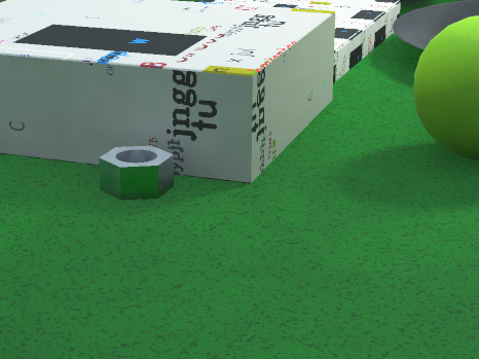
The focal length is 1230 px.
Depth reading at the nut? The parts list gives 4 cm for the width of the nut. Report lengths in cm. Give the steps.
Real size = 4.0 cm (from the question)
Edge pixels: (100, 172), (173, 172)
Apparent size = 173 - 100 = 73 px
Distance = focal length · real size / apparent size = 1230 · 4.0 / 73 = 67.4 cm
